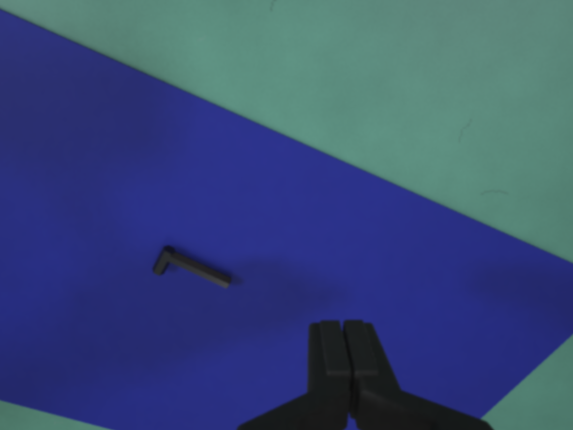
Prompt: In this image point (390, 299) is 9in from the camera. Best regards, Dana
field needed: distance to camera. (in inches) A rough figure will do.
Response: 9

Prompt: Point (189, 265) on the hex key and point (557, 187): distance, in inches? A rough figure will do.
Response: 8

